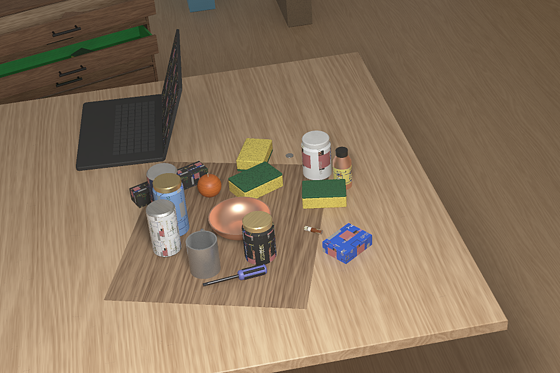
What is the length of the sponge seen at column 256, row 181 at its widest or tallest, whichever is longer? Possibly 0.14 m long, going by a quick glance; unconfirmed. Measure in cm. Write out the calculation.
Distance ≈ 239.7 cm
Endpoints: (232, 192), (278, 171)
Size in pixels = sqrt((278 - 232)^2 + (192 - 171)^2) = 51 px
Focal length ≈ 970 px
Physical size = distance * size in pixels / focal length = 239.7 * 51 / 970 = 12.6 cm
